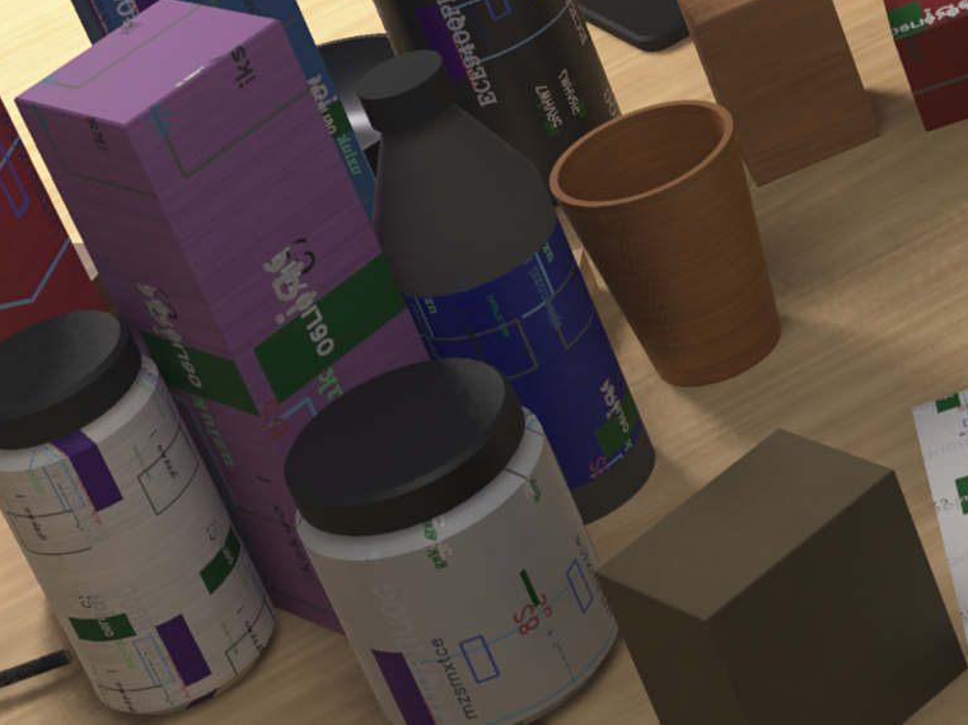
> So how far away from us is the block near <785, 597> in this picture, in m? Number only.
1.008
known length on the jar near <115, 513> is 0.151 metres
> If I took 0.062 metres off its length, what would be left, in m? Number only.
0.089
